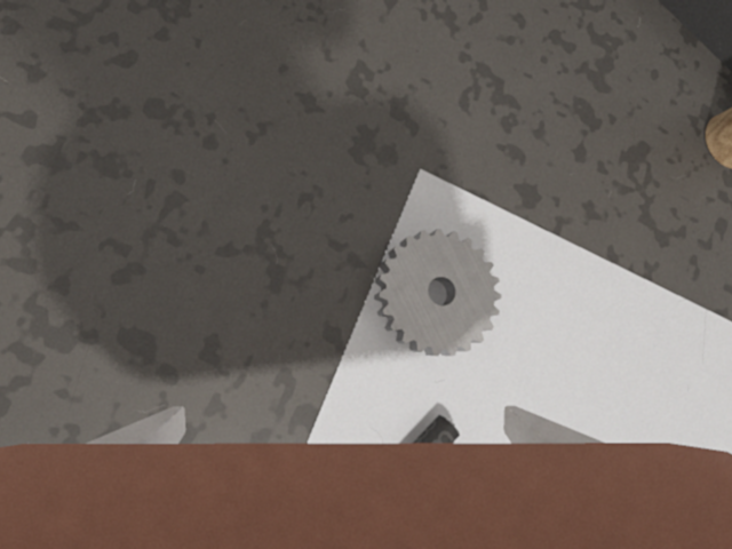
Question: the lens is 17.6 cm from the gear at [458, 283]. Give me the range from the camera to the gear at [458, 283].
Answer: 17.6 cm.

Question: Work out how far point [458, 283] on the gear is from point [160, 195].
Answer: Approx. 12.1 cm.

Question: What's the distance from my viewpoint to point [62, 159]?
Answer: Approx. 15.8 cm.

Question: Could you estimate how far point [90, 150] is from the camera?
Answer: Approx. 16.1 cm.

